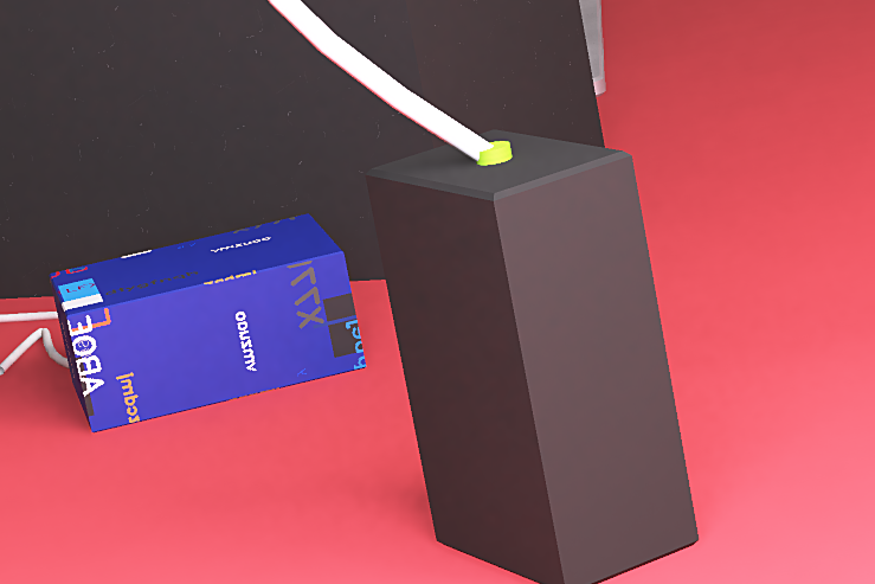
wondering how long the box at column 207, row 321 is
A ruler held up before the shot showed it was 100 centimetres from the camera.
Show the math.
Depth: about 100.0 cm (given)
Endpoints: (67, 354), (349, 288)
Apparent span = sqrt((349 - 67)^2 + (354 - 288)^2) = 290 px
Focal length: about 2990 px
Physical span = depth * apparent span / focal length = 100.0 * 290 / 2990 = 9.7 cm
